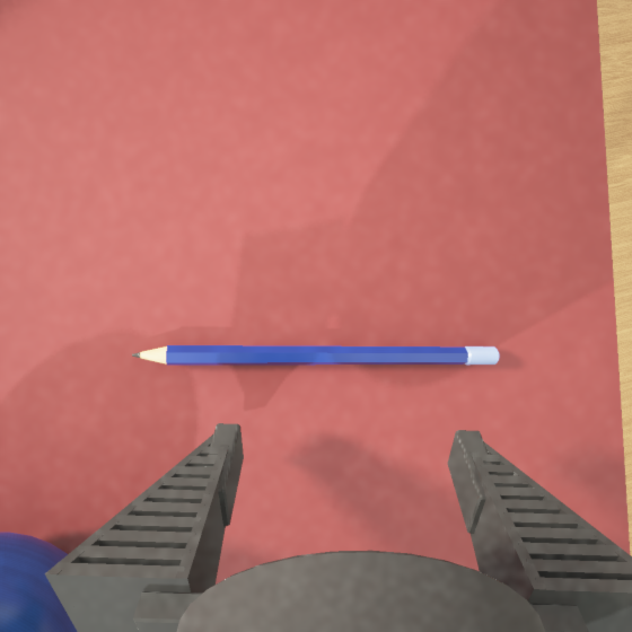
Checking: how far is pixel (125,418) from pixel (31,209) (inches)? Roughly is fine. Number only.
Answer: 3
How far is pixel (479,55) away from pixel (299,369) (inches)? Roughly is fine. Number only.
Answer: 5
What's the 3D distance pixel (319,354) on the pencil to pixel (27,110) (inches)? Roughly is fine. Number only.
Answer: 5
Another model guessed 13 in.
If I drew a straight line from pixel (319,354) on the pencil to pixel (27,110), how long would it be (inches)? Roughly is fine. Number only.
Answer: 5
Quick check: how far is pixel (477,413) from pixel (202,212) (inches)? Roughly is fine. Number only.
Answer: 5
